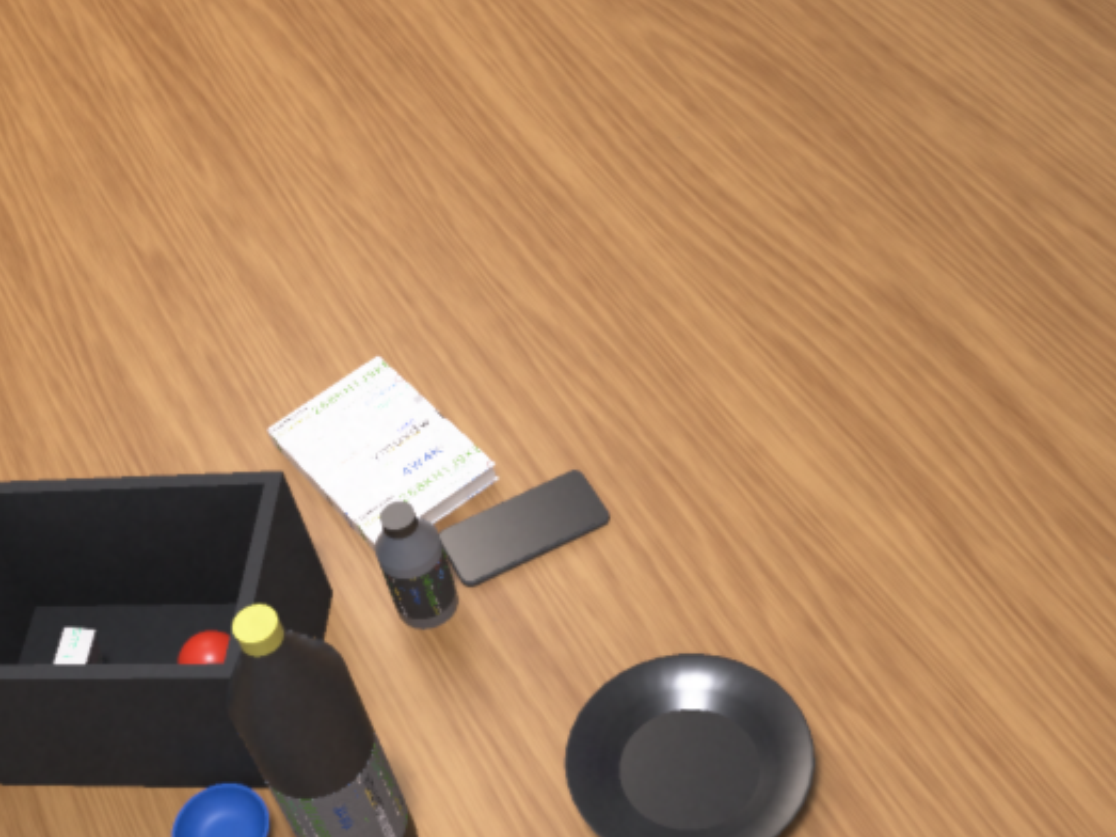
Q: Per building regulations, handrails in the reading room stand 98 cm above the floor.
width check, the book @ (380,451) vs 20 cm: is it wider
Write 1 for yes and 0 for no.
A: 0
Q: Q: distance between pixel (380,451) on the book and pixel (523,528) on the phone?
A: 16 cm
